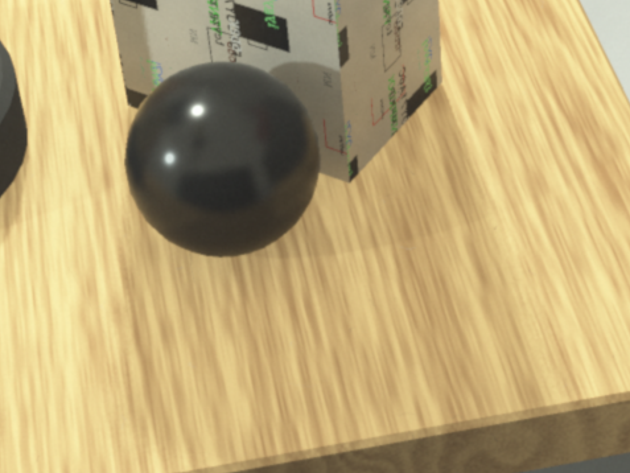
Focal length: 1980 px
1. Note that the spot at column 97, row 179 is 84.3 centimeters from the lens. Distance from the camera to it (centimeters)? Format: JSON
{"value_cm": 84.3}
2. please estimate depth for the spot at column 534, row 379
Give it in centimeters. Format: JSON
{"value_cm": 73.5}
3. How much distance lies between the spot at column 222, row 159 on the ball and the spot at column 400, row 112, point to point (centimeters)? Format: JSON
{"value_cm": 12.7}
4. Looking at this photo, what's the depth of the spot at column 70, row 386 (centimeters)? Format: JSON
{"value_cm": 75.1}
